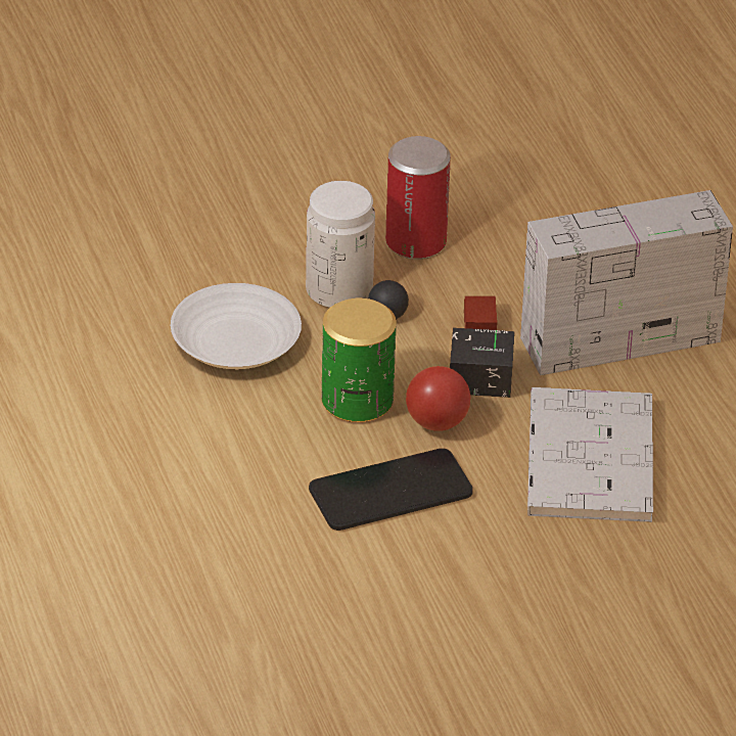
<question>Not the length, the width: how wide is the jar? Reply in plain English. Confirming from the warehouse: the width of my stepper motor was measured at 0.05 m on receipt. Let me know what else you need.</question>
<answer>The jar: about 0.07 m.</answer>
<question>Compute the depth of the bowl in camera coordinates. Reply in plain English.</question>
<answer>Somewhere near 3.95 m.</answer>
